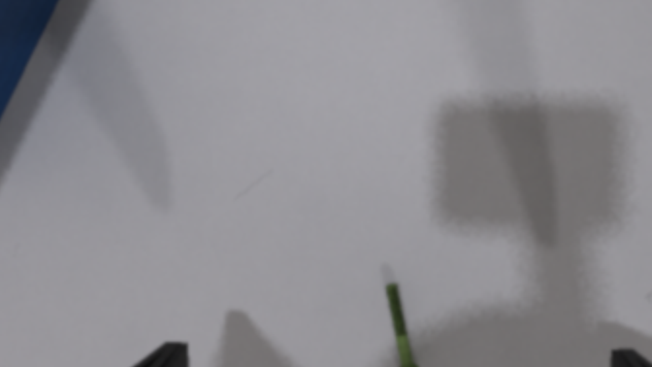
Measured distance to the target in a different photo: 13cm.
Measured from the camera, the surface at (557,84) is 13.7cm away.
